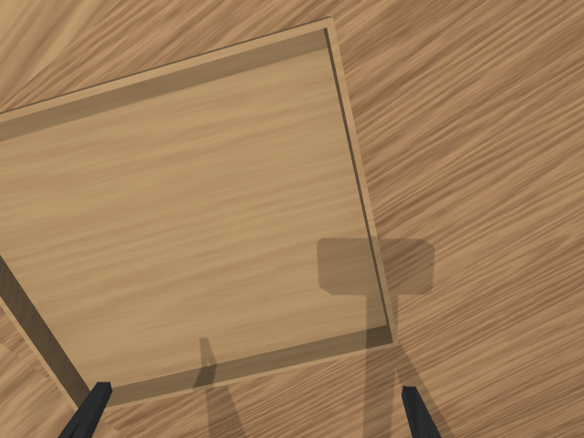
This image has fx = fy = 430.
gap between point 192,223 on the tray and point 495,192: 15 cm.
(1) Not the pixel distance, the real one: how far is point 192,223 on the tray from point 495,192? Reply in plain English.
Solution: 15 cm, as you mentioned.
